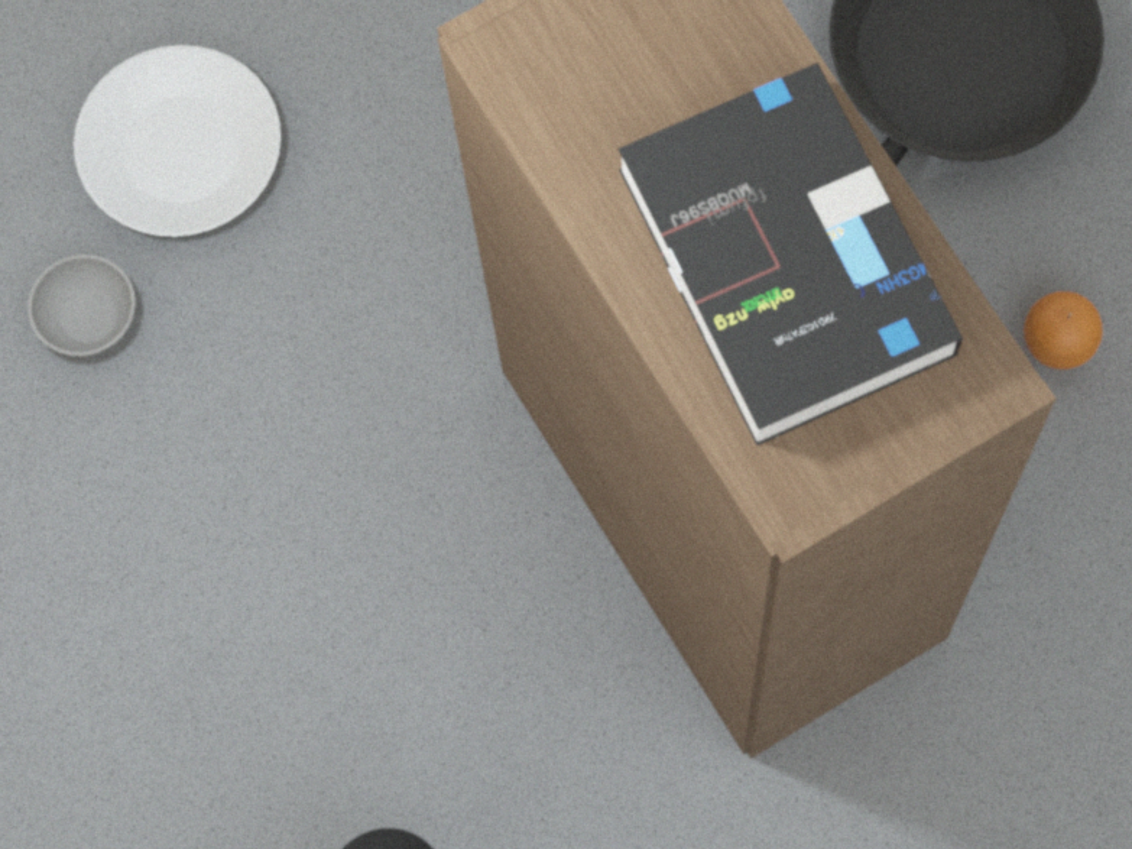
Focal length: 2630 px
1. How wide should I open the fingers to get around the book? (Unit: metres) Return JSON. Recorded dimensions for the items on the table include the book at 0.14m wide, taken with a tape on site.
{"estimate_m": 0.14}
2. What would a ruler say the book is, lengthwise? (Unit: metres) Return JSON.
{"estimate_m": 0.2}
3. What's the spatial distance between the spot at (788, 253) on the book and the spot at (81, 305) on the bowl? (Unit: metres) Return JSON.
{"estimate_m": 0.93}
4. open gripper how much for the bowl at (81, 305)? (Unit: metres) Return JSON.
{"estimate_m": 0.09}
